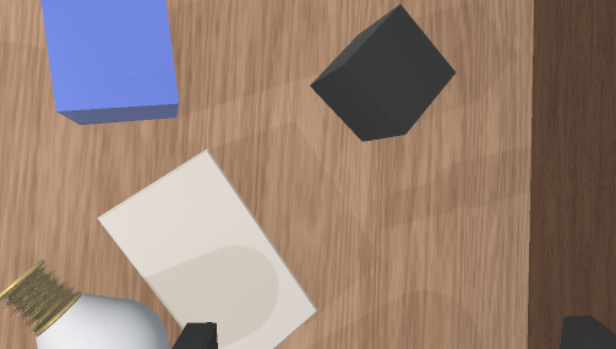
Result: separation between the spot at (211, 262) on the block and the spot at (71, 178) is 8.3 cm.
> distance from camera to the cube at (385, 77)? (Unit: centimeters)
around 20.4 cm
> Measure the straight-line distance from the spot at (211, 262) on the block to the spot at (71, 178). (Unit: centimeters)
8.3 cm
